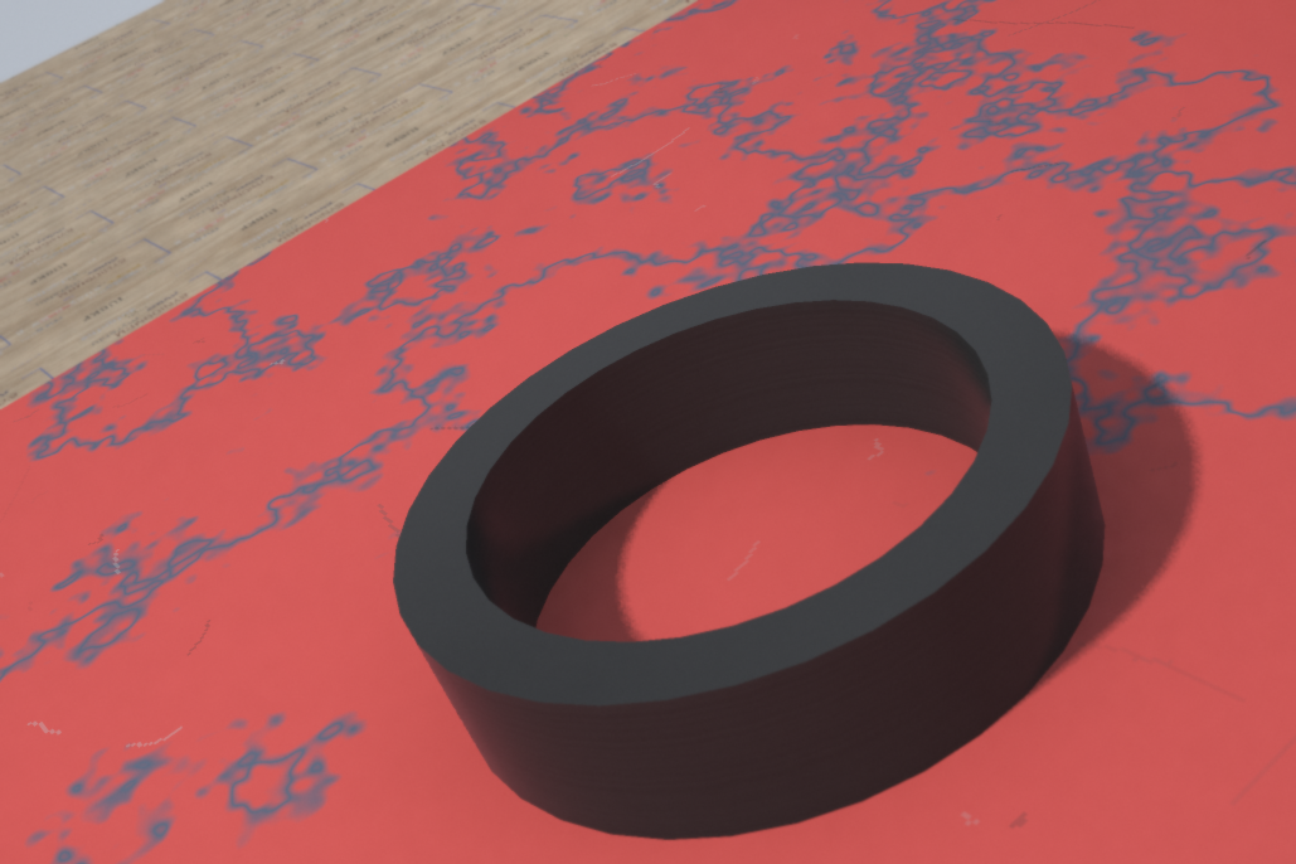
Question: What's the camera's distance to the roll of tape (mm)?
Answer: around 187 mm

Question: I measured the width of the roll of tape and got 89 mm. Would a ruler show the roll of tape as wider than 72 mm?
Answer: yes

